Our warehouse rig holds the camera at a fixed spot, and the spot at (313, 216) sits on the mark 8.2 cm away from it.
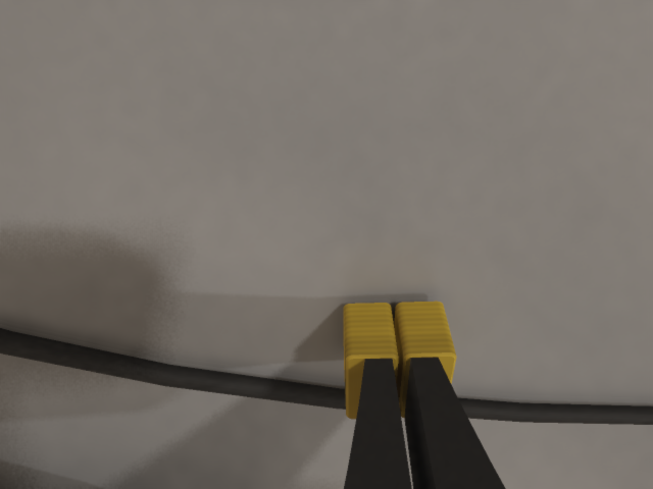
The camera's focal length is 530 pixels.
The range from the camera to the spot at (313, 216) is 8.2 cm.
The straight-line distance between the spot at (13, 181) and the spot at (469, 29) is 6.5 cm.
